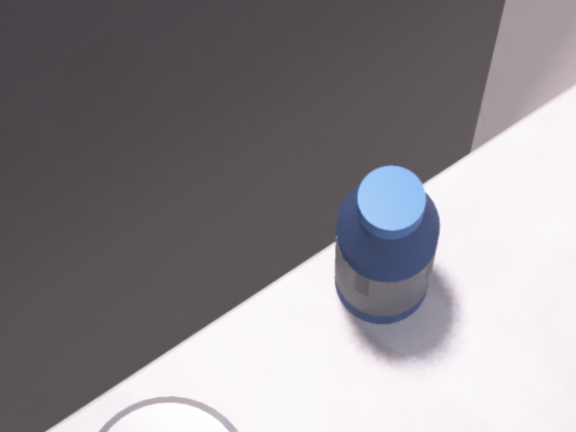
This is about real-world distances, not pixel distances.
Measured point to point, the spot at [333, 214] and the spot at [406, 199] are 67 cm apart.
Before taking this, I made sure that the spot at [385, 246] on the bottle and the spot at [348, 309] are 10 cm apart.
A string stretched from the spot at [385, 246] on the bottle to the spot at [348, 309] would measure 10 cm.
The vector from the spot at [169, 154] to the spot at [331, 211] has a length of 35 cm.
